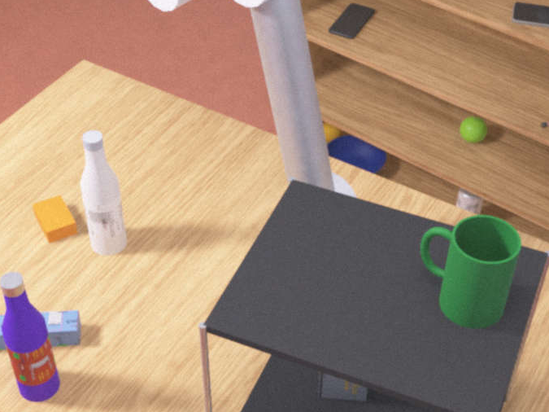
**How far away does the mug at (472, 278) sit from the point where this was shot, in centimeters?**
The camera is 106.3 centimeters from the mug at (472, 278).

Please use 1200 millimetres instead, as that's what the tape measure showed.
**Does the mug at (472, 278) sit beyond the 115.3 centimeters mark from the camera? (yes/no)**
Yes

